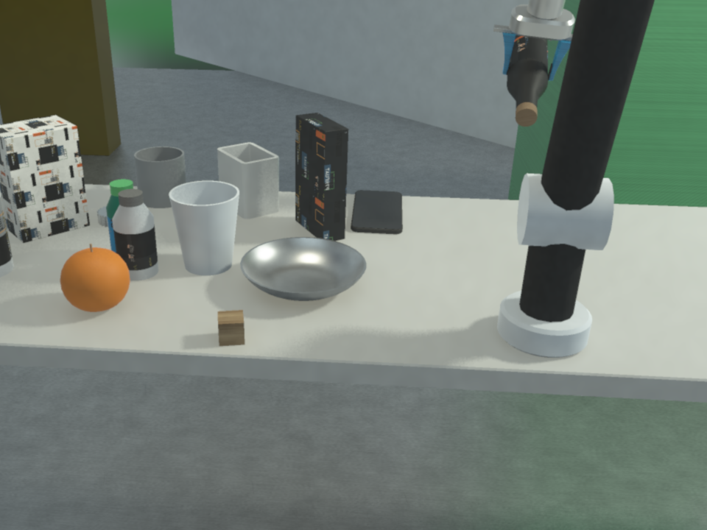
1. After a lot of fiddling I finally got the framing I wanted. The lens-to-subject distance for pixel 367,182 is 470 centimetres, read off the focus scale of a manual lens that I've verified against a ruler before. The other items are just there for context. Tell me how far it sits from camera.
470 centimetres.
